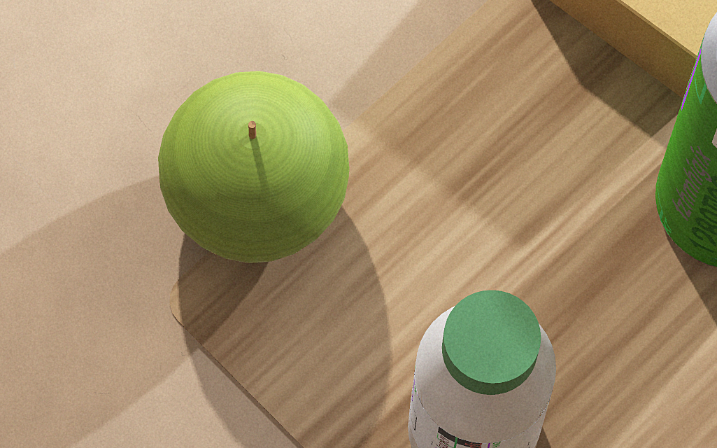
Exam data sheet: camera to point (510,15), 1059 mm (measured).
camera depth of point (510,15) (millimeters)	1059
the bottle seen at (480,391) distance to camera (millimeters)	914
